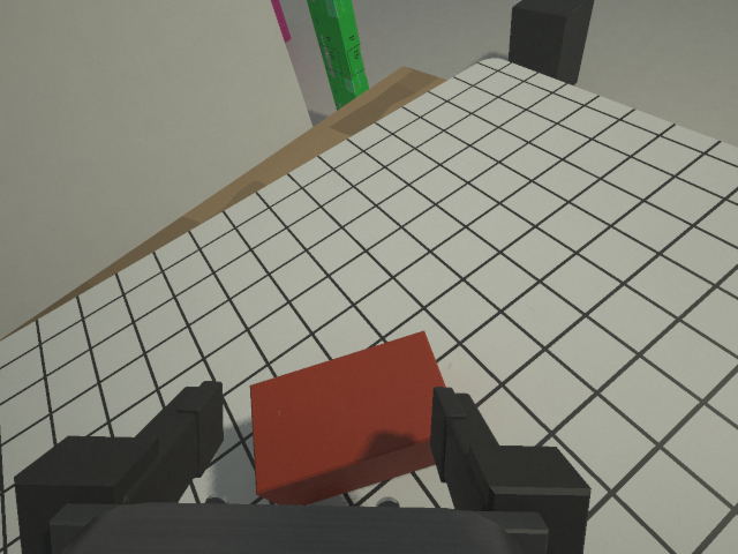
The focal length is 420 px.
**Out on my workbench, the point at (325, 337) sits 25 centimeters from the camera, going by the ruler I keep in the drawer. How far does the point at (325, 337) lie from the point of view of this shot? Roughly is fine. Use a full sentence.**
The point at (325, 337) sits 25 centimeters from the camera.

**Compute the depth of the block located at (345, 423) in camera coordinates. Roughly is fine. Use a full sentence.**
The depth of the block located at (345, 423) is 17 centimeters.

